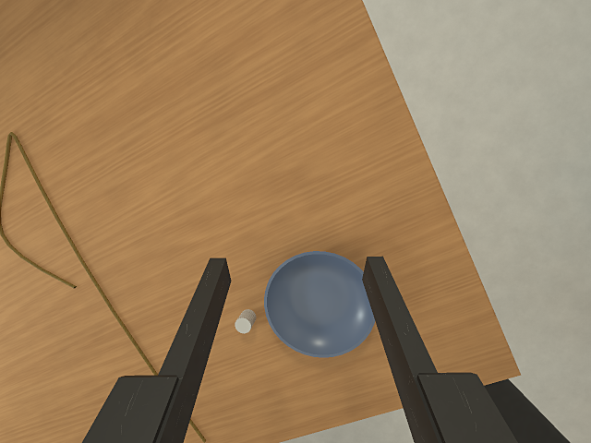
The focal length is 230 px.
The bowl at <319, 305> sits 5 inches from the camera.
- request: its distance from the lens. 5 inches
